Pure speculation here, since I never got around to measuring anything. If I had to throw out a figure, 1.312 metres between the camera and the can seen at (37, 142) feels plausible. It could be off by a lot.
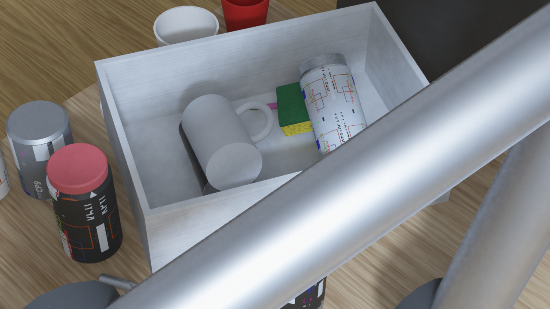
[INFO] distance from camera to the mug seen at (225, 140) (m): 1.03
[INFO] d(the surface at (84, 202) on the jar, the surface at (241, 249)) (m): 0.466
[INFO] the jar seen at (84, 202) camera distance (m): 1.015
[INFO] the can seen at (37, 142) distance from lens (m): 1.086
